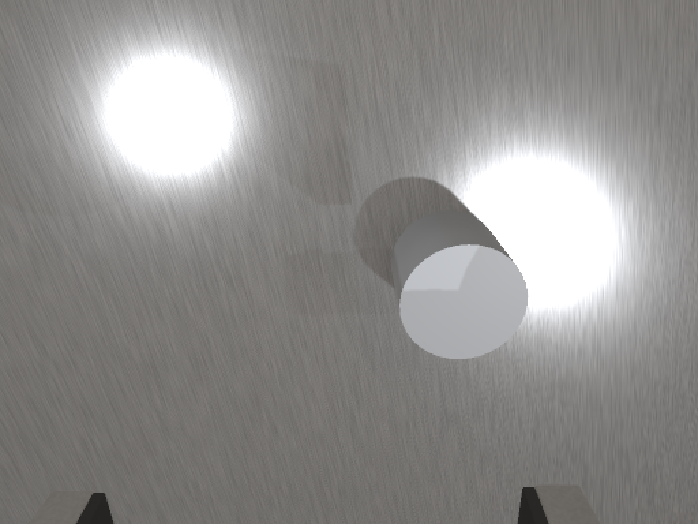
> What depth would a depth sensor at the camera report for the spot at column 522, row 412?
21.7 centimeters
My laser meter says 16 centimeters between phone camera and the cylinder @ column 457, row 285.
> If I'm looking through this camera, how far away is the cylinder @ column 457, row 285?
16 centimeters
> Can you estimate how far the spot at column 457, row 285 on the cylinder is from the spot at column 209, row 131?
9.4 centimeters
